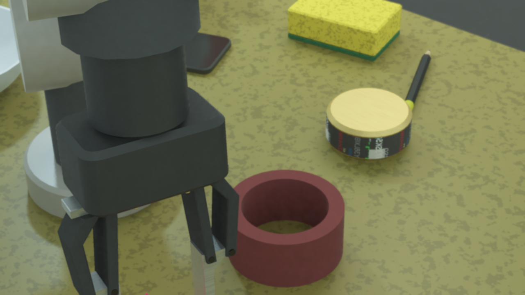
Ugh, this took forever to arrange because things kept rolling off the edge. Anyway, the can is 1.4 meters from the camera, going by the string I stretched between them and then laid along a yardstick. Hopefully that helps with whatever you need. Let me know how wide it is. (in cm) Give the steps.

Distance from the camera = 140.0 cm (your figure)
Edge pixels: (326, 121), (411, 127)
Apparent span = sqrt((411 - 326)**2 + (127 - 121)**2) = 85 px
Focal length ~ 1100 px
Physical span = distance from the camera * apparent span / focal length = 140.0 * 85 / 1100 = 10.8 cm
